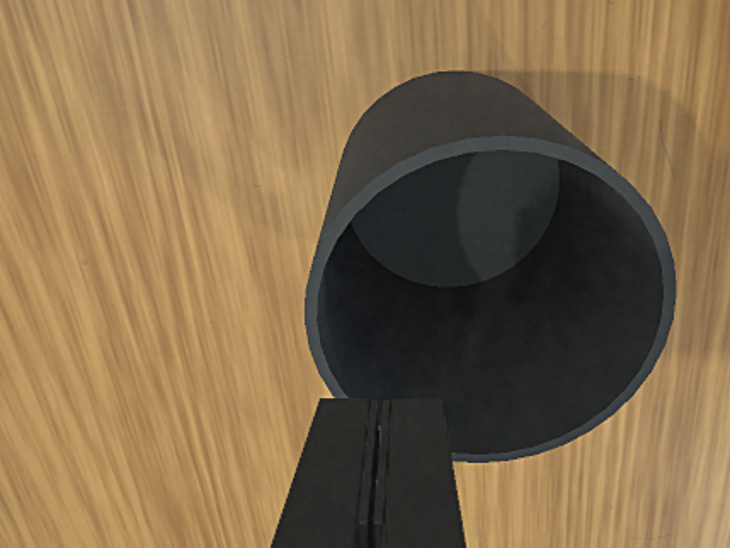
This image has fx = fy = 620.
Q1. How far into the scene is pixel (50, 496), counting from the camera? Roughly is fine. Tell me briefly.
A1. About 0.32m.

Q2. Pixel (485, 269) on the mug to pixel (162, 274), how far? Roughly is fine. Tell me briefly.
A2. I'd say 0.13m.

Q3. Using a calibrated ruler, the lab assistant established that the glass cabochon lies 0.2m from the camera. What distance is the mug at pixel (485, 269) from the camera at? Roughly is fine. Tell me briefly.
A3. Looks like 0.25m.

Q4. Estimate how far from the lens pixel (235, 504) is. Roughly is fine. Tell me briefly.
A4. It's 0.32m away.

